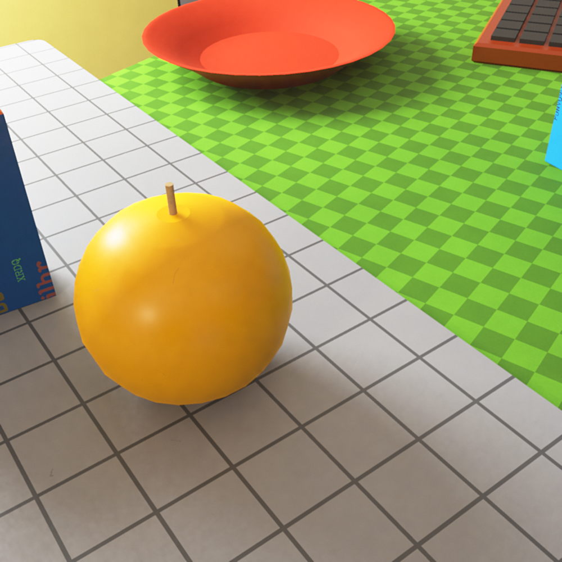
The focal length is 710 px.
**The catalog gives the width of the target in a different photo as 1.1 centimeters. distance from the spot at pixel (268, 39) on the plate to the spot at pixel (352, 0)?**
~7.1 centimeters

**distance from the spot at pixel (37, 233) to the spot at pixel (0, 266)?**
~1.9 centimeters

